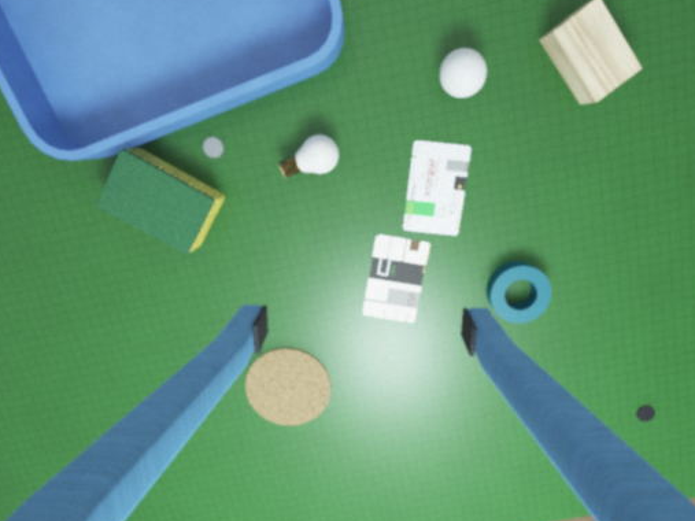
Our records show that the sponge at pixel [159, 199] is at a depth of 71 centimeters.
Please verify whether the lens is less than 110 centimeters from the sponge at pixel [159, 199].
yep
